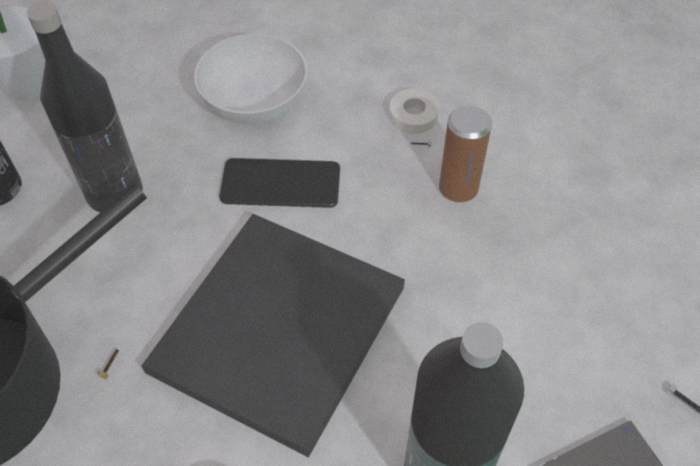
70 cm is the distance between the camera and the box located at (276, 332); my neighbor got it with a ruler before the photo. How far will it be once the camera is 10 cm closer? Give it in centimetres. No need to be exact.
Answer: It works out to 60 cm.
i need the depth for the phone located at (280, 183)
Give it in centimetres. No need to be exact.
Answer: Depth: 81 cm.
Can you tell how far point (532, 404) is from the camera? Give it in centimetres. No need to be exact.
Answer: It's 68 cm away.
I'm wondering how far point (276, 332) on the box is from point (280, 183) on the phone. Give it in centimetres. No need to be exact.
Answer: 17 cm
